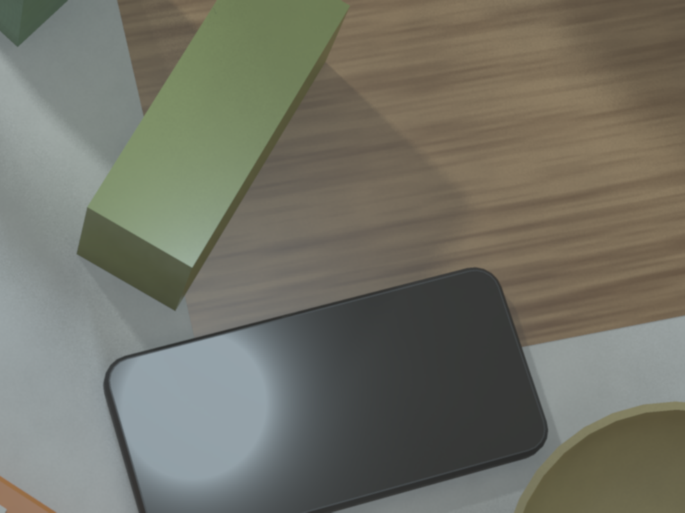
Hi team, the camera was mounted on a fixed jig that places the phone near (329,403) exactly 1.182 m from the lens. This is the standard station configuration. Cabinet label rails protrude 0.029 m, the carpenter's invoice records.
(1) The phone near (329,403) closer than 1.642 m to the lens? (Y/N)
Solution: Y
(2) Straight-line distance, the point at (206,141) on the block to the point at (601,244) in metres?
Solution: 0.22 m
